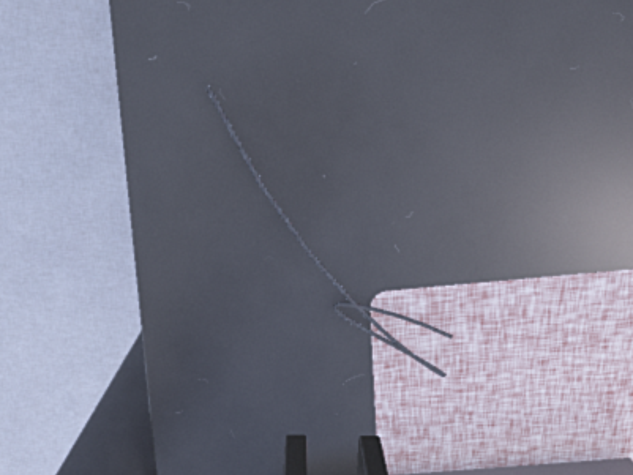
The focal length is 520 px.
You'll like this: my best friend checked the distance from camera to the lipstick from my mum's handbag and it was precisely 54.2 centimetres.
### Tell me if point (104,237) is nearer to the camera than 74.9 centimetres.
no

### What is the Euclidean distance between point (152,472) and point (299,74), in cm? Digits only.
37.3

